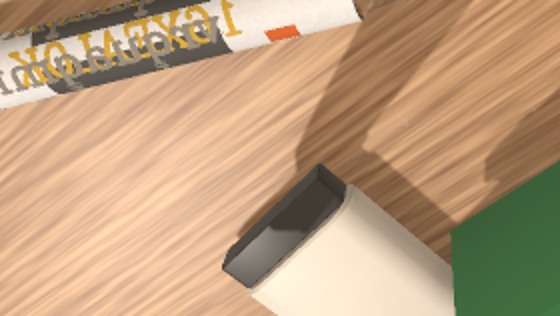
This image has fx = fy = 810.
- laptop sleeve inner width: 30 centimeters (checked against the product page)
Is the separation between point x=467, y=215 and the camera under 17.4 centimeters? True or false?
True
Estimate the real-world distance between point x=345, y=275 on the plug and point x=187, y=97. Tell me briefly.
About 4 centimeters apart.
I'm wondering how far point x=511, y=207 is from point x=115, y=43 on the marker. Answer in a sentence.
I'd say 6.9 centimeters.
